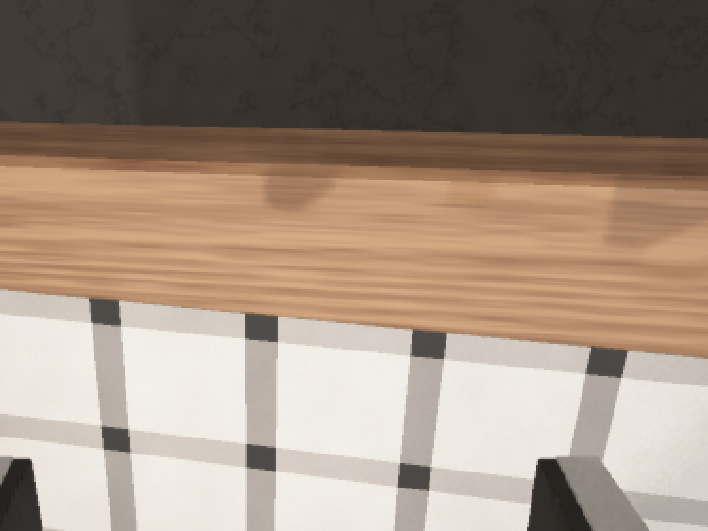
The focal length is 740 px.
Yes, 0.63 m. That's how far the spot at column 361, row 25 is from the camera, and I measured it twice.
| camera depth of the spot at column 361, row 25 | 0.63 m |
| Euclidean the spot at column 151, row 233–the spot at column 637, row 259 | 0.073 m |
